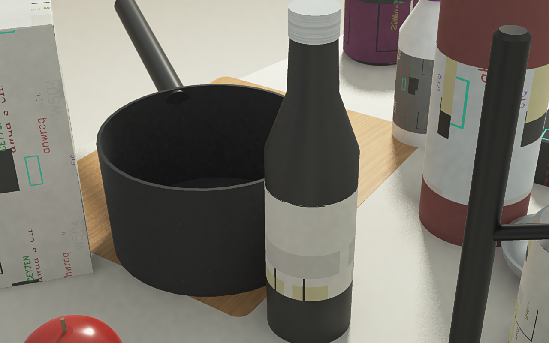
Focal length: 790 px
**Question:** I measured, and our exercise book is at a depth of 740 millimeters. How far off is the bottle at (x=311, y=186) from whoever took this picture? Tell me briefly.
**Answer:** Maybe 475 millimeters.

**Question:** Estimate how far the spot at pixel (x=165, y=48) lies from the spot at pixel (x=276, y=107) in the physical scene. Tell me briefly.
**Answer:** 1988 millimeters

